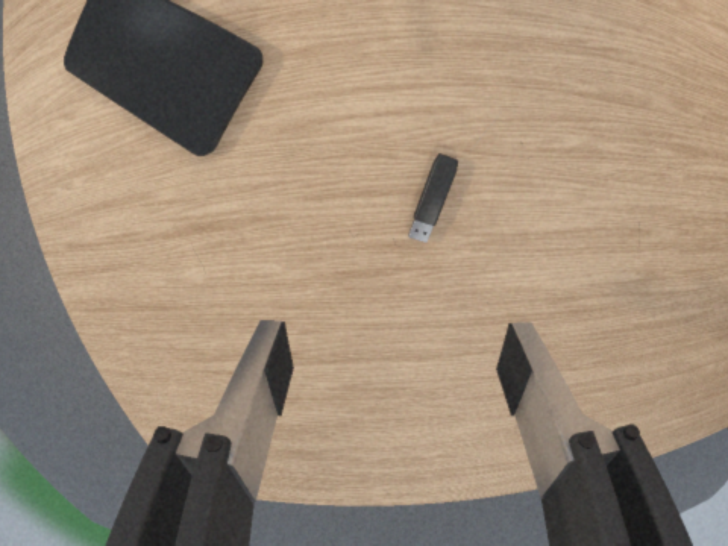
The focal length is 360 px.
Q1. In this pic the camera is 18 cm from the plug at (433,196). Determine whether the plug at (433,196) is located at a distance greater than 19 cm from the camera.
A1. no

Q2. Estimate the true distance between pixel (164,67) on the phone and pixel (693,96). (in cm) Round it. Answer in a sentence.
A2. I get 32 cm.

